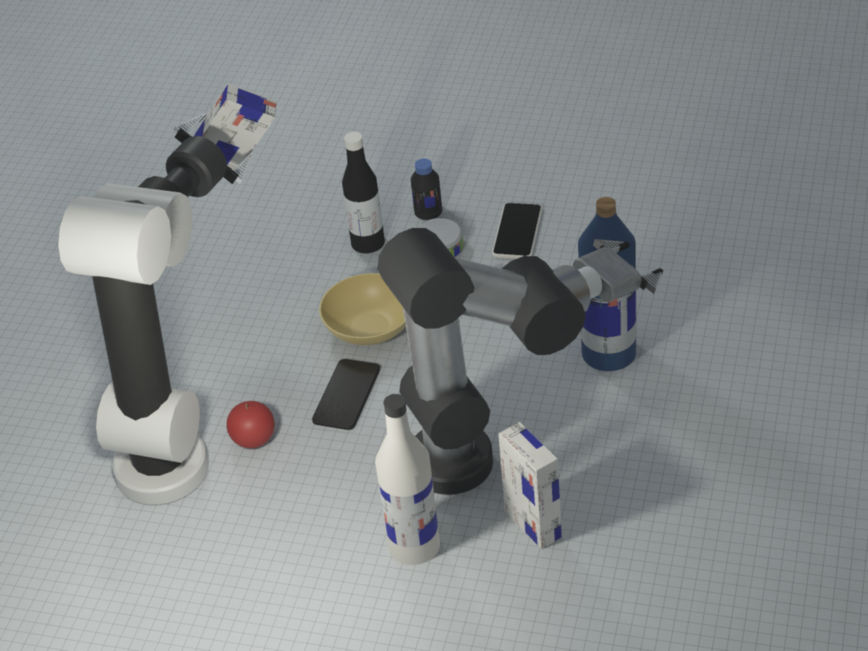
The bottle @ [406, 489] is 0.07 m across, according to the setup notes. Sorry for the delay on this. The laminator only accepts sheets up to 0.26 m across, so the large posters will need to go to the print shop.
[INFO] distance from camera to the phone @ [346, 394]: 2.7 m
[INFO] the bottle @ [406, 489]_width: 0.07 m
